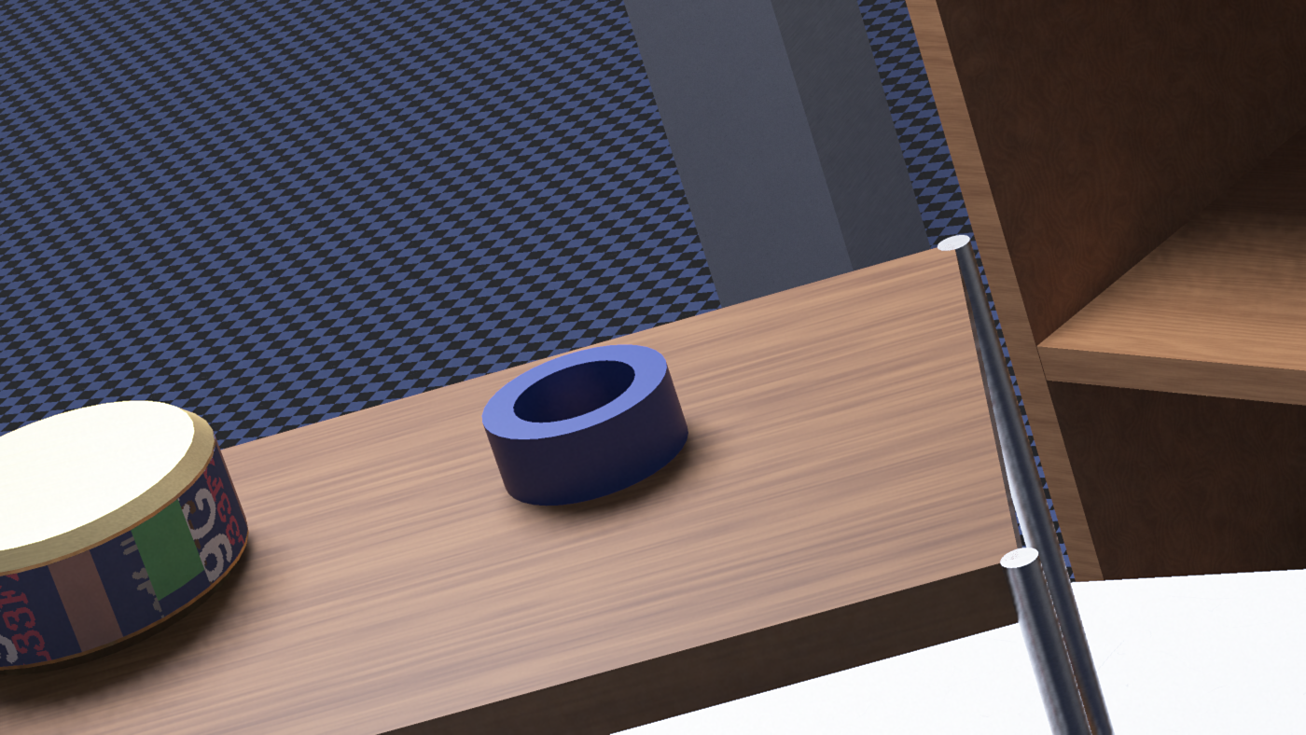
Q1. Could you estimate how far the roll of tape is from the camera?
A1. Approximately 1106 mm

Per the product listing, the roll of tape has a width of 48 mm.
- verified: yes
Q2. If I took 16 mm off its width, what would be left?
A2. 32 mm

